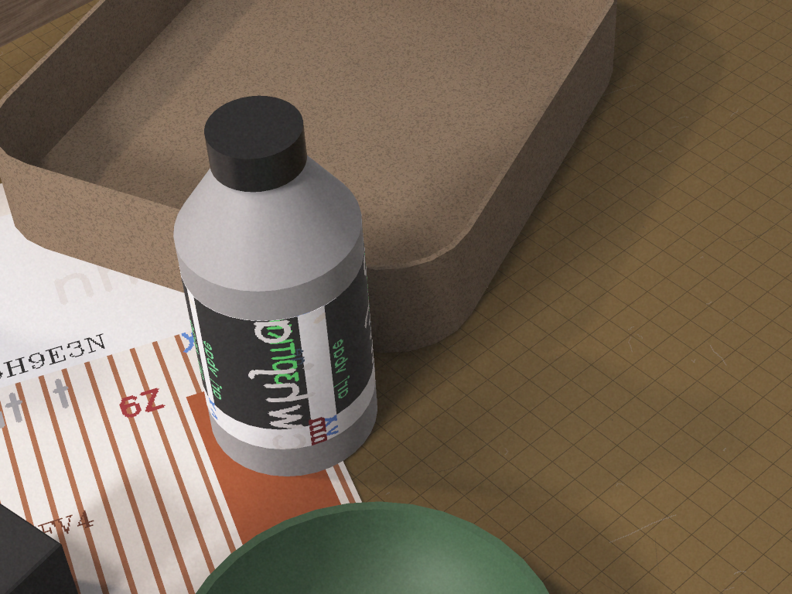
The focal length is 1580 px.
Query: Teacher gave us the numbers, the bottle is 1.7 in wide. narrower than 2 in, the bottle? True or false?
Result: true
